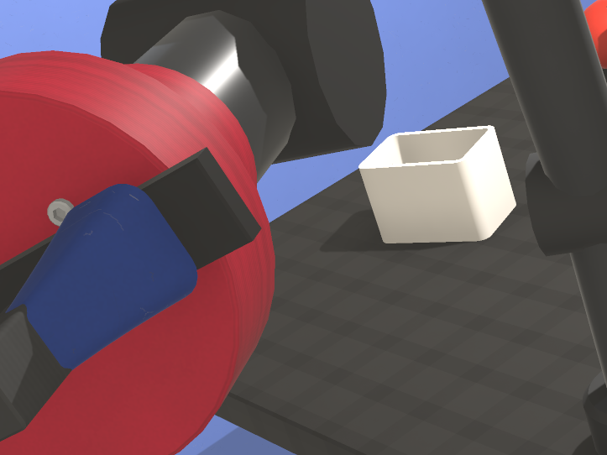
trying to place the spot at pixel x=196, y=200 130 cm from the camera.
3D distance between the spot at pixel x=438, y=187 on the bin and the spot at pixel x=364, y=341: 14.3 cm
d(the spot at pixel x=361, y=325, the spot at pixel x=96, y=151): 77.1 cm
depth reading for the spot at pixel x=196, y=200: 24 cm
